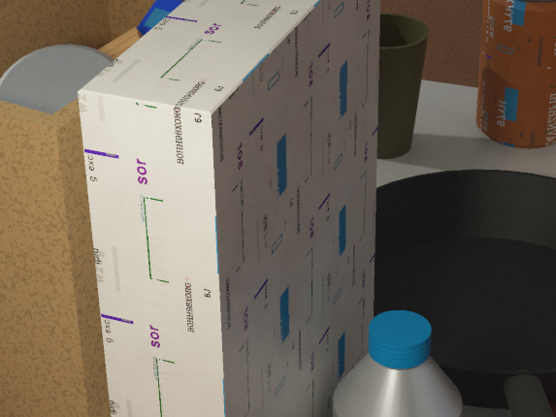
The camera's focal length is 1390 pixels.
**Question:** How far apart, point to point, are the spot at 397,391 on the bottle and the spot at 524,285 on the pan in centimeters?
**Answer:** 30.4 cm

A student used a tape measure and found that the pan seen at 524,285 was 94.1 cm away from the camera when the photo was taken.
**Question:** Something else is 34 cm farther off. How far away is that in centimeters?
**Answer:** 128.1 cm

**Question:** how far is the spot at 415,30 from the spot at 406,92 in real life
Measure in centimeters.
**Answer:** 5.4 cm

